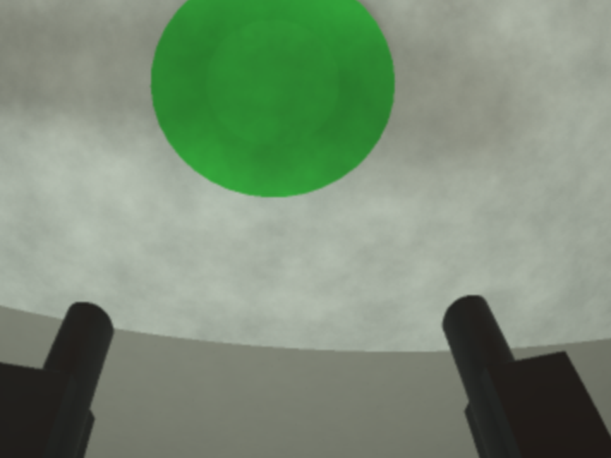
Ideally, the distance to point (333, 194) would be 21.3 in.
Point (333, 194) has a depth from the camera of 13.7 in.
